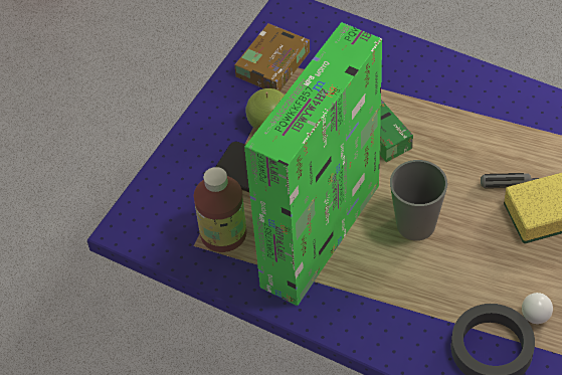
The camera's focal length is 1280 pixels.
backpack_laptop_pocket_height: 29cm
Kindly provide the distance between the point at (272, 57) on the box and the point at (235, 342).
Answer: 84cm.
